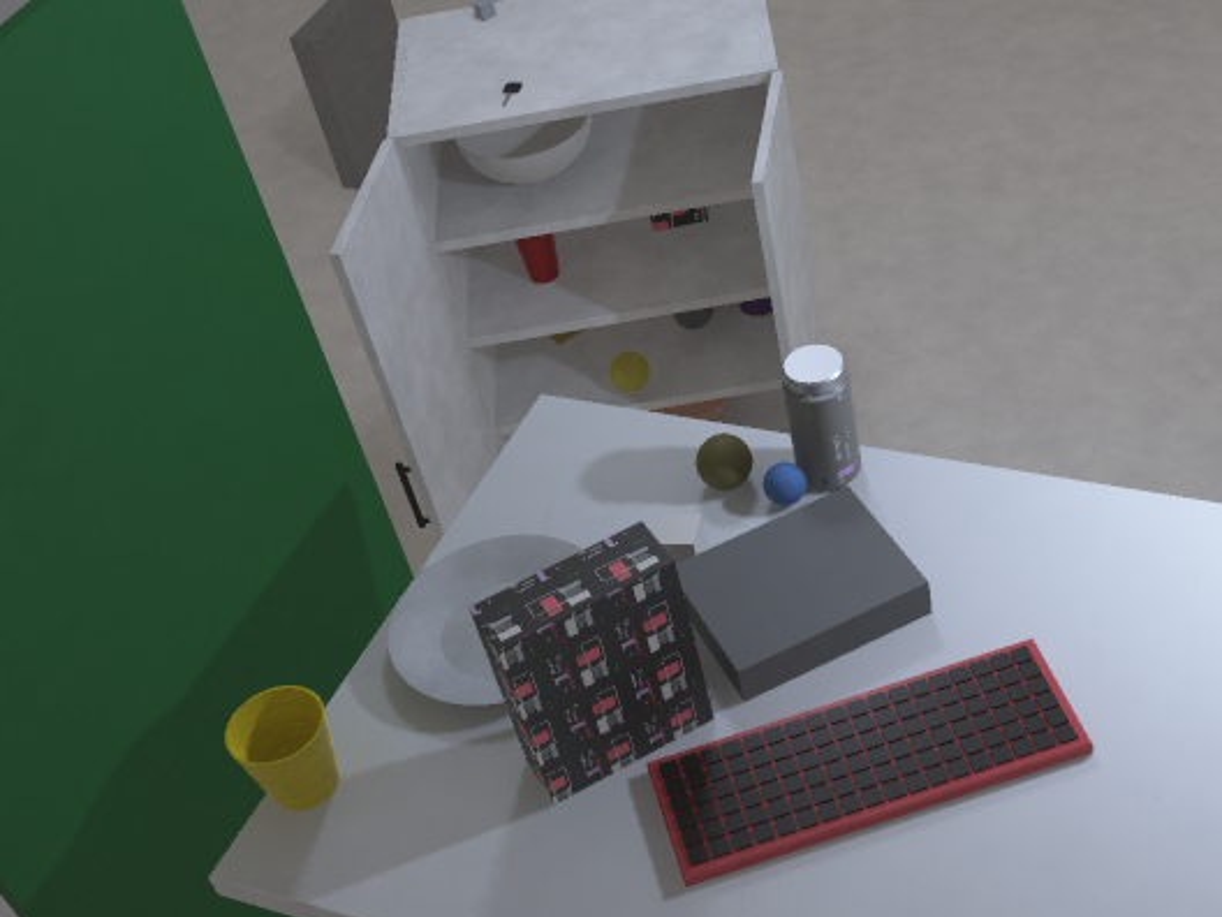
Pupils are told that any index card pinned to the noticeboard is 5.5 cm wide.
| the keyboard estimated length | 35 cm |
